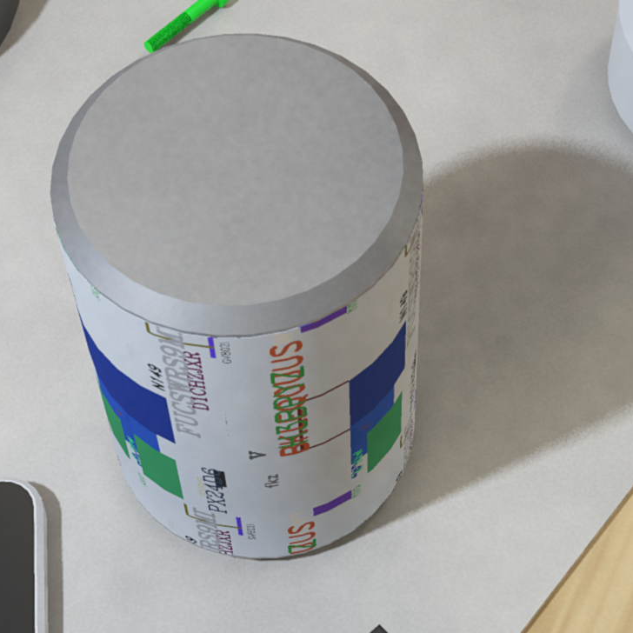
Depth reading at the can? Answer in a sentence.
Along the camera's viewing axis, the can is 33.4 cm out.
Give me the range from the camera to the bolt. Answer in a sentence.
In camera coordinates, the bolt has a depth of 50.4 cm.
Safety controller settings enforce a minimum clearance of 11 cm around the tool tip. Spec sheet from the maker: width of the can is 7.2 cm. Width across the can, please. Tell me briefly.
Width-wise, the can comes in at 7.2 cm.
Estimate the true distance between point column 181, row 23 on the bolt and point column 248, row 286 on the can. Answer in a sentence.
Measured in 3D, the distance from point column 181, row 23 on the bolt to point column 248, row 286 on the can is 19.2 cm.
